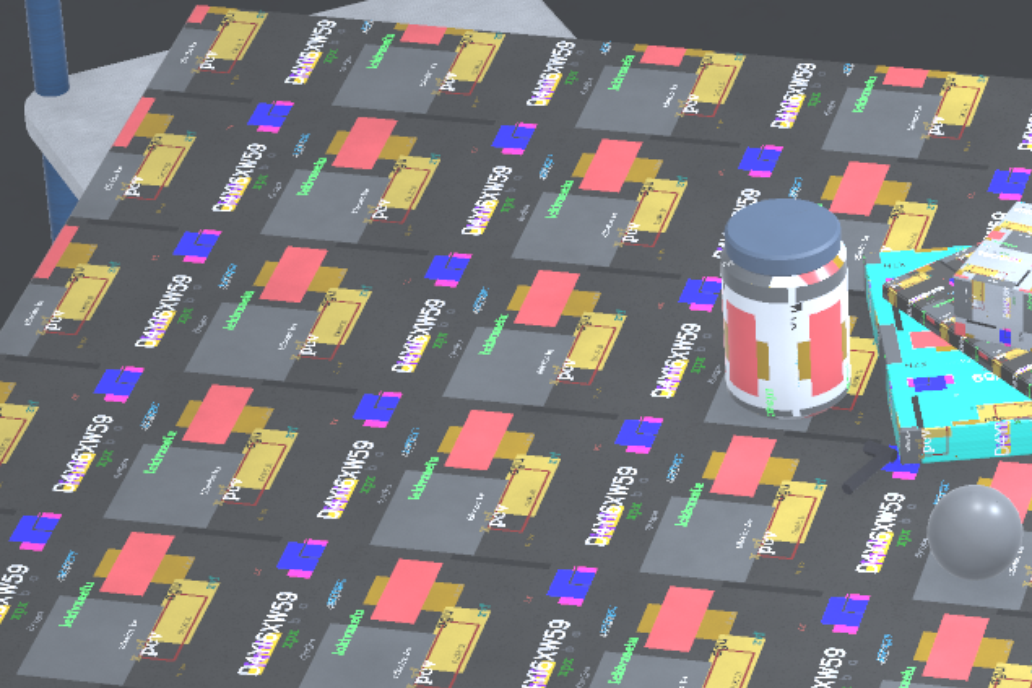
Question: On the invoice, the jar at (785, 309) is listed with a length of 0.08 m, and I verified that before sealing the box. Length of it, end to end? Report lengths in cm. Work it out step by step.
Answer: Physical size: about 8.0 cm, as given
Answer: 8.0 cm
